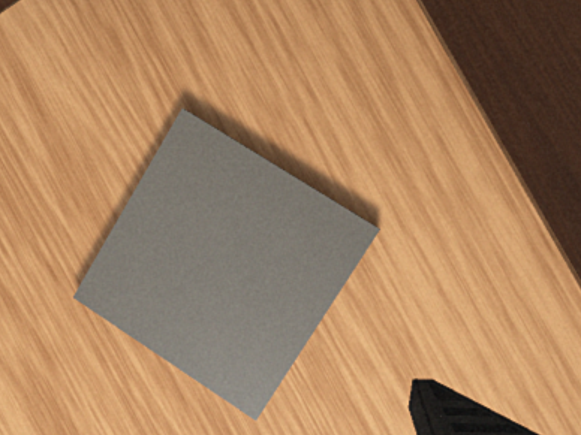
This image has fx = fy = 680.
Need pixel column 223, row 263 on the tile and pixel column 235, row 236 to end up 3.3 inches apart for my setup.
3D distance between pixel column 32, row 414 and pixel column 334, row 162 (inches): 6.8
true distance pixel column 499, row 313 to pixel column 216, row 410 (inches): 4.7
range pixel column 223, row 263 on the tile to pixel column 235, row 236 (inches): 0.5
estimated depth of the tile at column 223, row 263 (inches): 10.8
